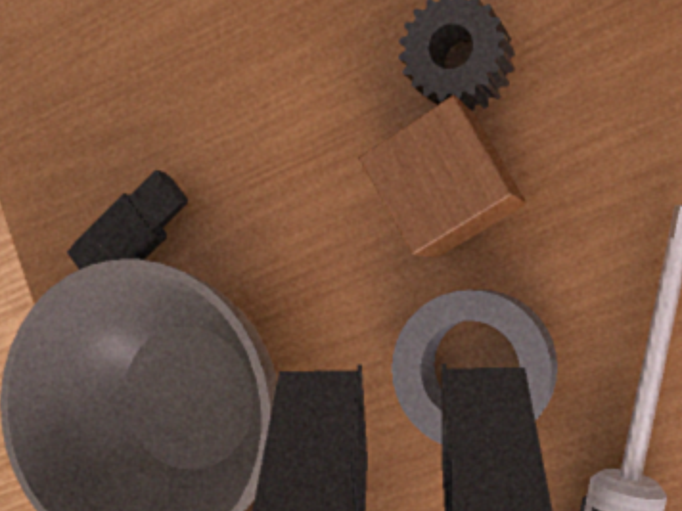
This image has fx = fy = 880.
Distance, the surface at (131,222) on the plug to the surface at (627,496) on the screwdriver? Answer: ~195 millimeters.
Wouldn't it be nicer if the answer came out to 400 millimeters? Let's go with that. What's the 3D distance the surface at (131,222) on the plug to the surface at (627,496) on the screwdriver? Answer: ~195 millimeters.
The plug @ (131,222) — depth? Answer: ~325 millimeters.
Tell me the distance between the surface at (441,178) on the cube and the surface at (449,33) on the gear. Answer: ~53 millimeters.
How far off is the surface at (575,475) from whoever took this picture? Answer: ~281 millimeters.
